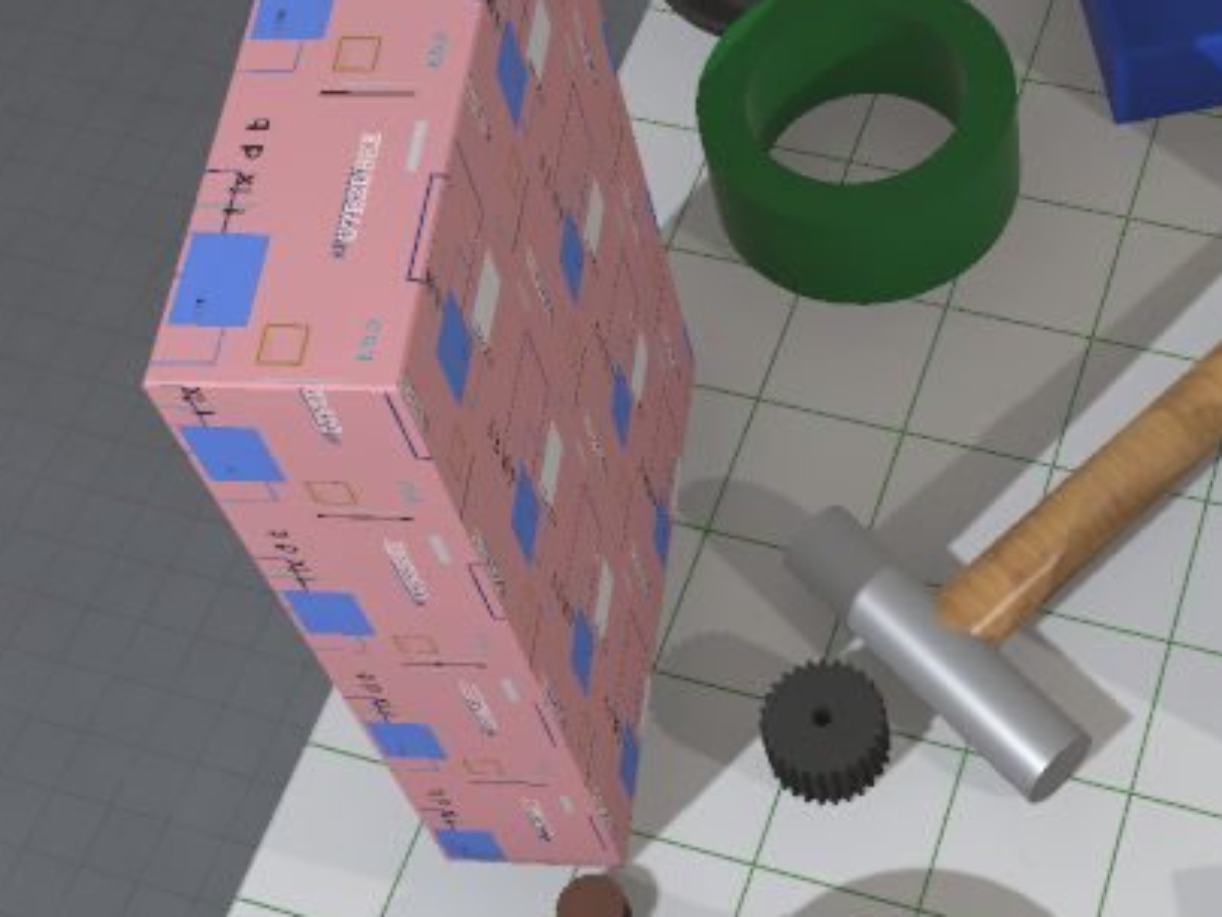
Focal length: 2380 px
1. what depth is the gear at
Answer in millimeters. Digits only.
710
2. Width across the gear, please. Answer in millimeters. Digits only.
37
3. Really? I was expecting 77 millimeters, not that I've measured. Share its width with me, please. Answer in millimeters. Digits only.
37
